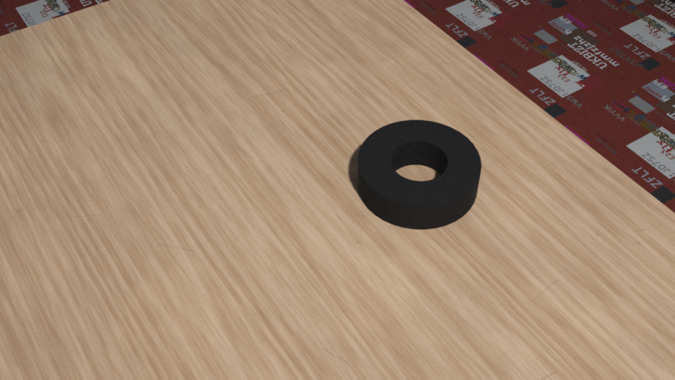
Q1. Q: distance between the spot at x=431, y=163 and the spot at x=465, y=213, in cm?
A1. About 4 centimeters

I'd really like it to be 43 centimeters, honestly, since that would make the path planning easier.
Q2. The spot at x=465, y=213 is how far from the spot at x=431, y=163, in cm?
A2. About 4 centimeters

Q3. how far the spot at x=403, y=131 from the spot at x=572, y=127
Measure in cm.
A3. About 106.9 centimeters

